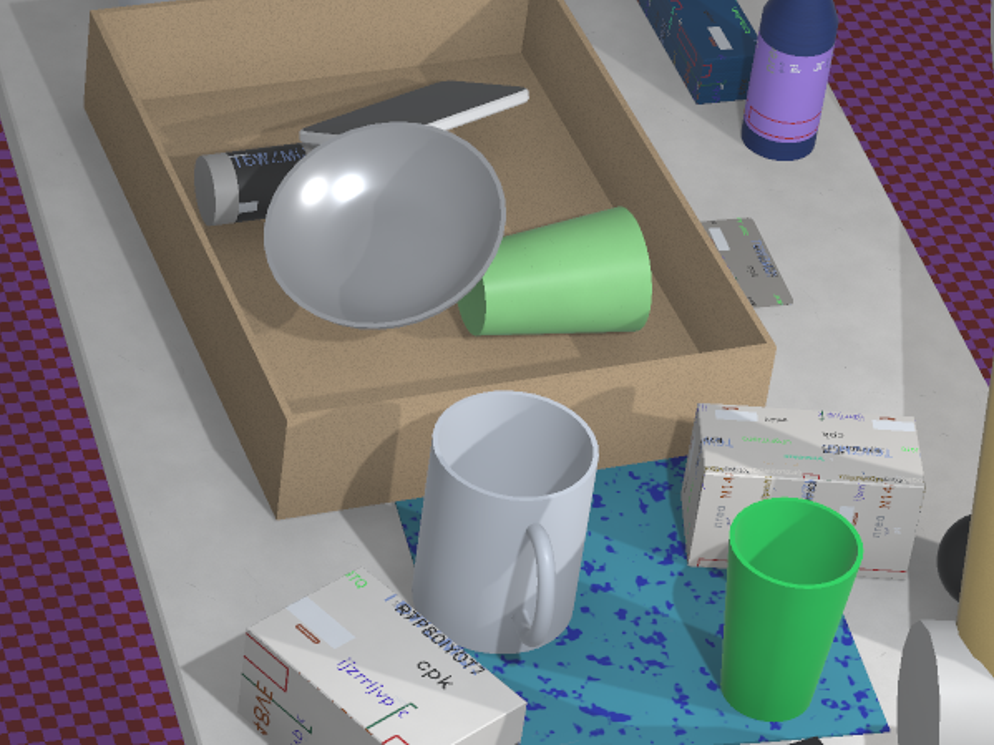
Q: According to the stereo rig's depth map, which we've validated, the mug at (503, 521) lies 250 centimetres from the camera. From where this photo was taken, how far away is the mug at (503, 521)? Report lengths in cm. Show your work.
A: Depth = 250.0 cm, as given
No estimate is needed, so the answer is 250.0 cm.
